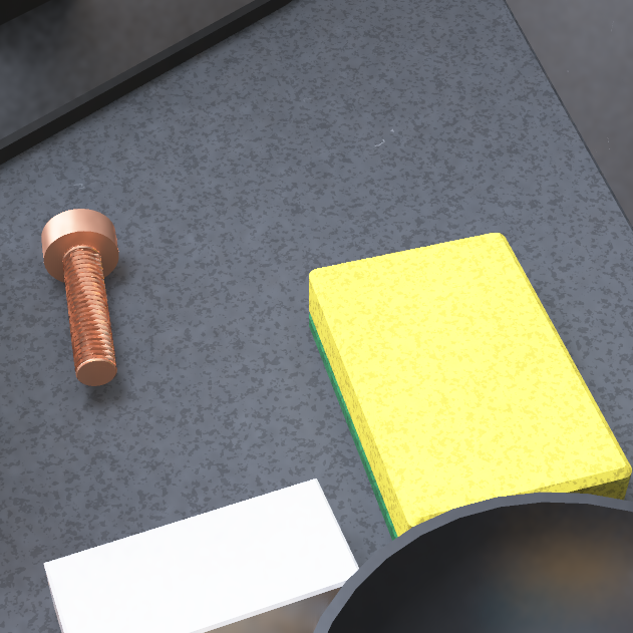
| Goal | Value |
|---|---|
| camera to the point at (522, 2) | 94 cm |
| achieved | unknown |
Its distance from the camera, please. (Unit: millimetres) 961 mm
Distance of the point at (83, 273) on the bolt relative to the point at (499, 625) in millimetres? 161 mm
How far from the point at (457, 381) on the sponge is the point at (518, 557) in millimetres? 55 mm
